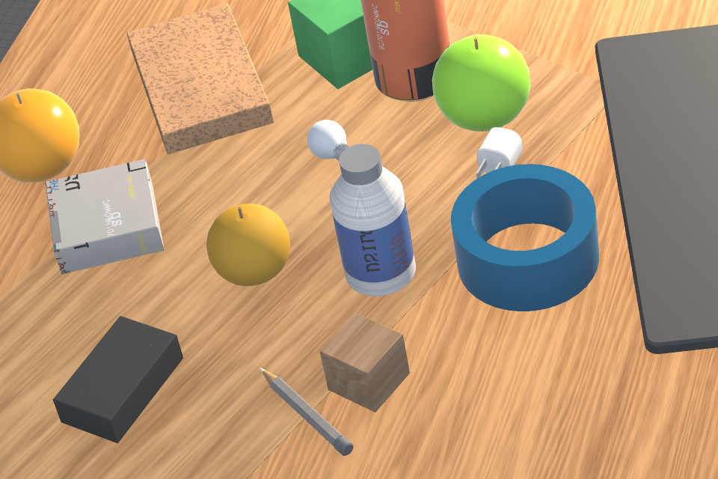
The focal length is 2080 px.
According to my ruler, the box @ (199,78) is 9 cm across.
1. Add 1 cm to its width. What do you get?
10 cm
